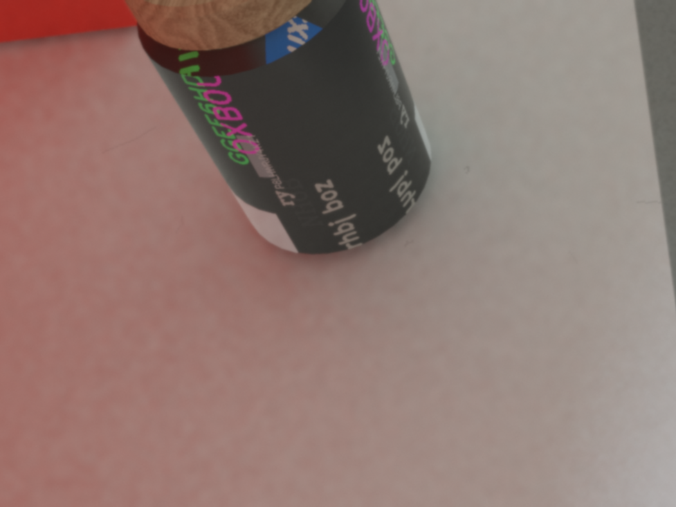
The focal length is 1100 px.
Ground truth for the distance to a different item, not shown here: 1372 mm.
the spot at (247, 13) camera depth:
266 mm.
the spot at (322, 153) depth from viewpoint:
304 mm.
